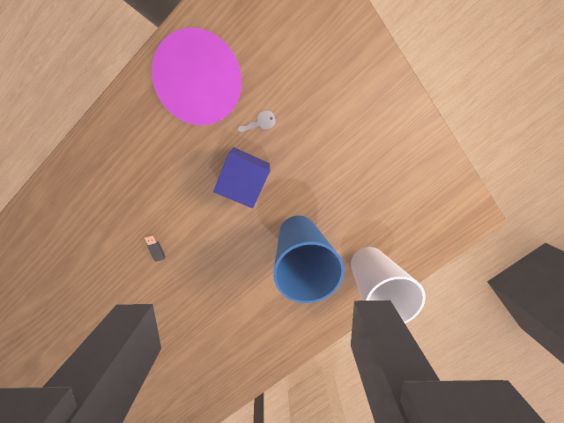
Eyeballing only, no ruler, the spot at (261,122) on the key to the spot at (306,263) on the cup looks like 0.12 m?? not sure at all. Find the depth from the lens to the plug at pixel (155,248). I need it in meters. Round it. 0.38 m.
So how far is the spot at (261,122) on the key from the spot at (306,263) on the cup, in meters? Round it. 0.19 m.
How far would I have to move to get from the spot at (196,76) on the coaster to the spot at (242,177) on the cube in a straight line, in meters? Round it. 0.13 m.
